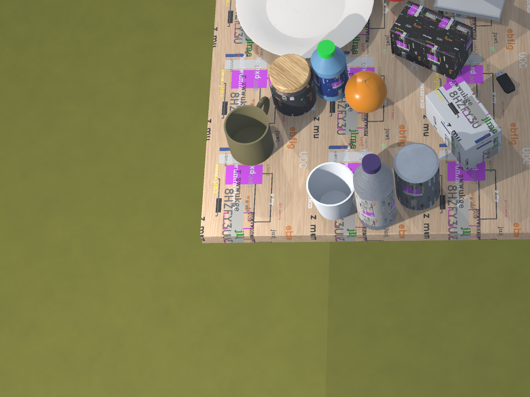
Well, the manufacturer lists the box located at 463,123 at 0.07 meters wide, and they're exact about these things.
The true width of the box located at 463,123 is 0.07 meters.
